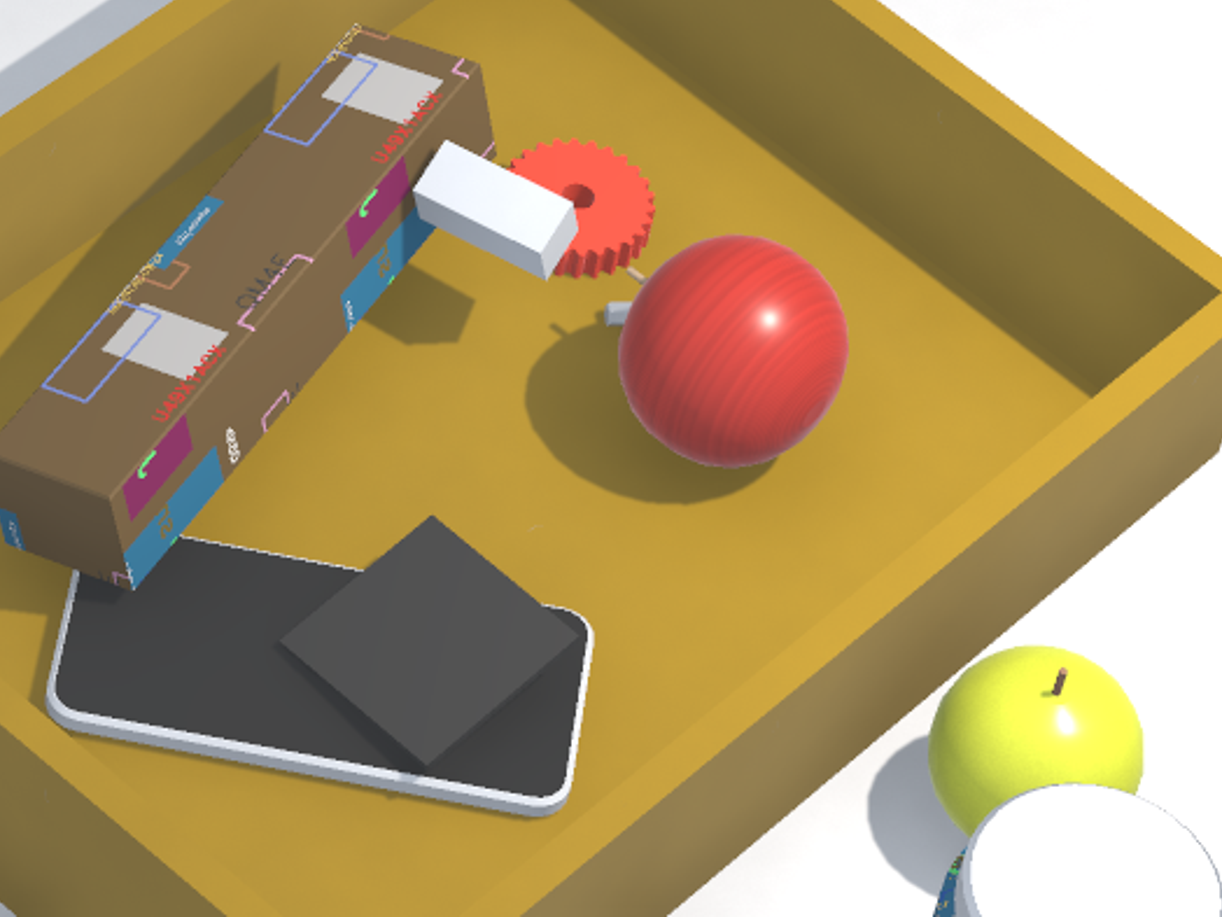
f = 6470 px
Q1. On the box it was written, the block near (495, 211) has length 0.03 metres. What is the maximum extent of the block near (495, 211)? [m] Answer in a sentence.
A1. The overall length of the block near (495, 211) works out to 0.03 metres.

